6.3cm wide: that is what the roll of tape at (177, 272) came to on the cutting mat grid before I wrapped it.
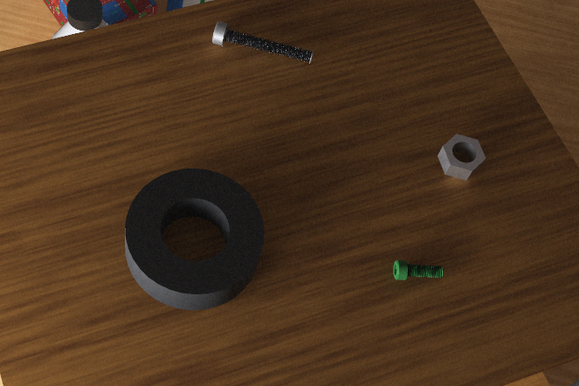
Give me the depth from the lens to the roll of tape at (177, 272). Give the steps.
Real span ≈ 6.3 cm (as stated)
Edge pixels: (125, 239), (263, 239)
Span in pixels = 263 − 125 = 138 px
Focal length ≈ 990 px
Depth = focal length × real span / span in pixels = 990 × 6.3 / 138 = 45.2 cm
